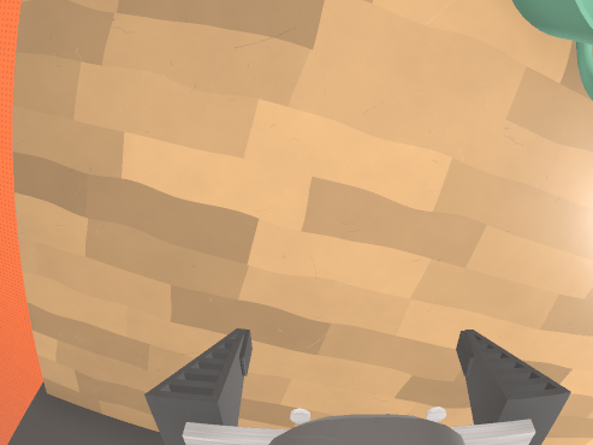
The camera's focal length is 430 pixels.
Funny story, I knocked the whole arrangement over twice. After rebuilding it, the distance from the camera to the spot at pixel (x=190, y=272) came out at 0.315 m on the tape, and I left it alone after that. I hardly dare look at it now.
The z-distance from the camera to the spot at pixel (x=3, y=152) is 1.282 m.
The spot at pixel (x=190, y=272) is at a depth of 0.315 m.
